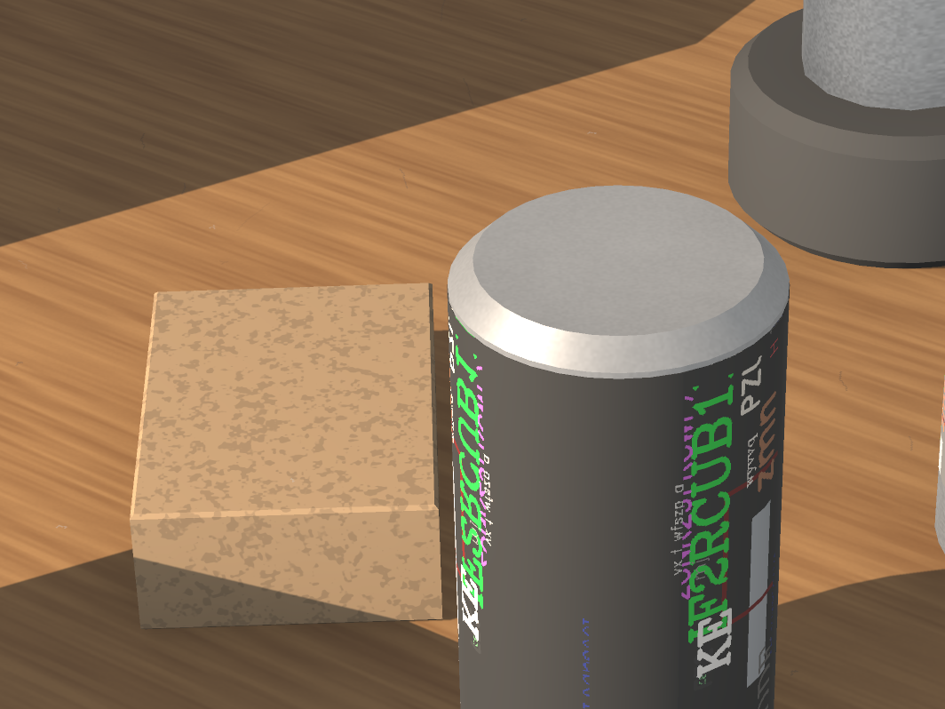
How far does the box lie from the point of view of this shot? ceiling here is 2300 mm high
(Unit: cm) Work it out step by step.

Real span: about 6.0 cm
Edges: (136, 460), (437, 451)
Apparent span = sqrt((437 - 136)^2 + (460 - 451)^2) = 301 px
Focal length: about 3200 px
Depth = focal length * real span / apparent span = 3200 * 6.0 / 301 = 63.8 cm
